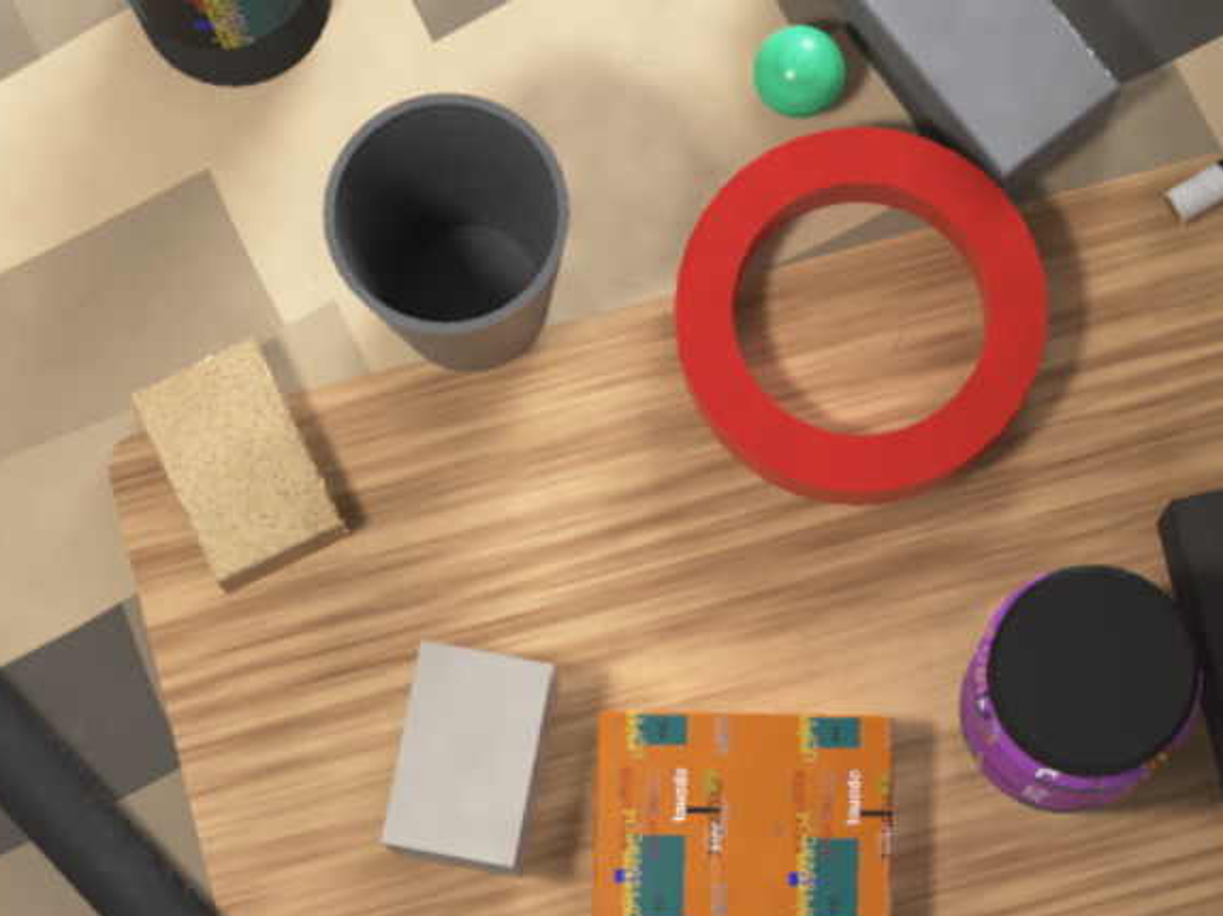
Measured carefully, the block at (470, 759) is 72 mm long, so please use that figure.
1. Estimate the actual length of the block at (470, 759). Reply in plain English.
It's 72 mm, as stated.
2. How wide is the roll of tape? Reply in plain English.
128 mm wide.
